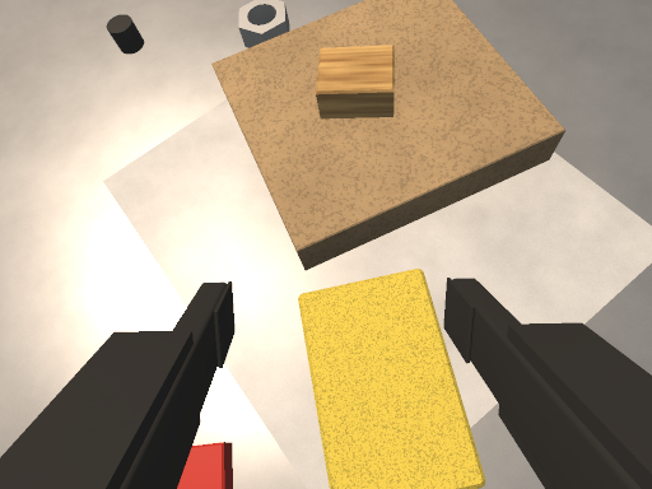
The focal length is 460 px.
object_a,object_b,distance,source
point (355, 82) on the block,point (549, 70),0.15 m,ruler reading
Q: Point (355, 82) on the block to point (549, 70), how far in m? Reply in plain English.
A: You said it's 0.15 m.
